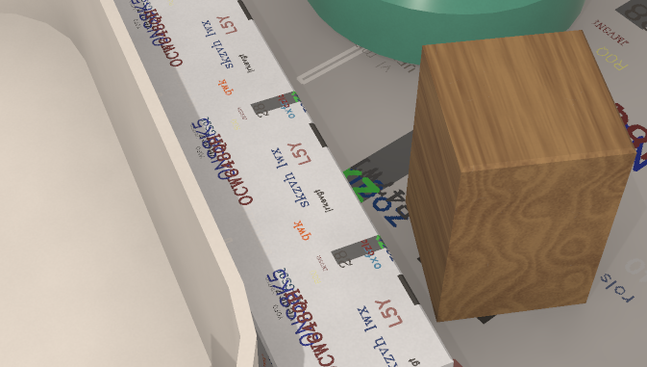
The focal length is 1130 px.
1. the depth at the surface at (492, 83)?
About 32.1 centimeters
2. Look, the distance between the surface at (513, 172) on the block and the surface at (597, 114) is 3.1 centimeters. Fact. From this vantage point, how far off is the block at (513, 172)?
About 30.2 centimeters
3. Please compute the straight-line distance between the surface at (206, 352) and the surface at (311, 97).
About 11.5 centimeters
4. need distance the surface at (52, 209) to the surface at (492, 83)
About 15.6 centimeters
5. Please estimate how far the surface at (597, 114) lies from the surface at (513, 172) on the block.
3.1 centimeters
